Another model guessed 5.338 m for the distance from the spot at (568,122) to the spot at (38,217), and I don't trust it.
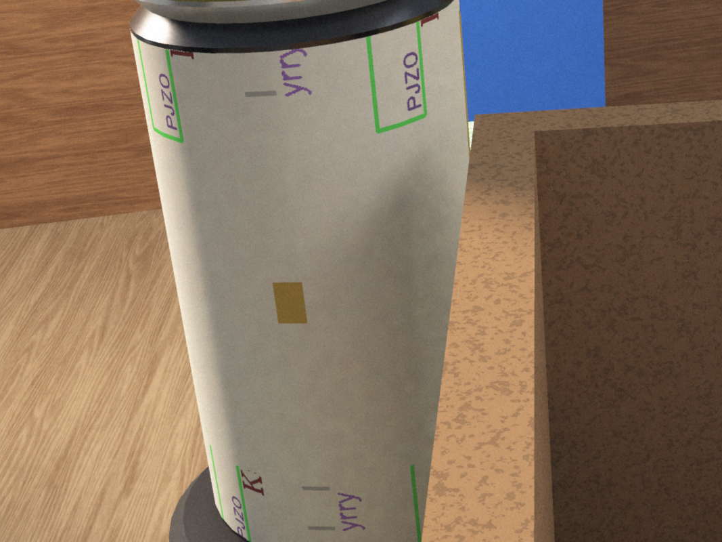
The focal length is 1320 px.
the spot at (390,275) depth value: 0.257 m.
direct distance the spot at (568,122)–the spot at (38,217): 2.607 m.
